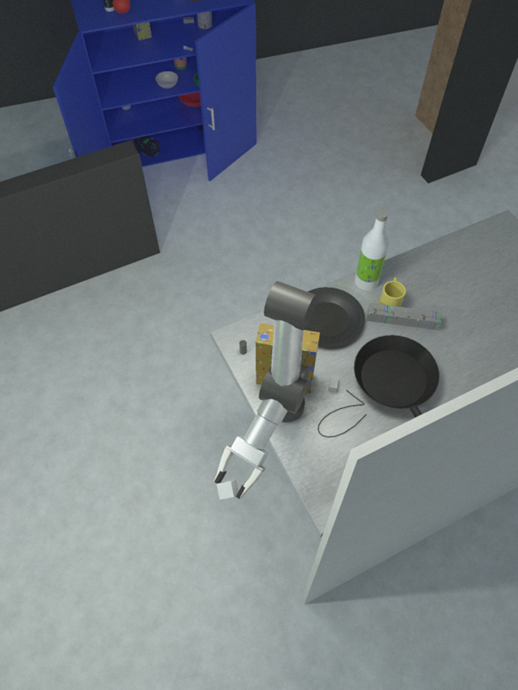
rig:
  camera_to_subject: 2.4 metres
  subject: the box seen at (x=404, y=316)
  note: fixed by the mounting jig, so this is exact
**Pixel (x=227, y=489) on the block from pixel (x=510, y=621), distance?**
1.9 metres

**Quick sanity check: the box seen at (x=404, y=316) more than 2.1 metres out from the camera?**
Yes

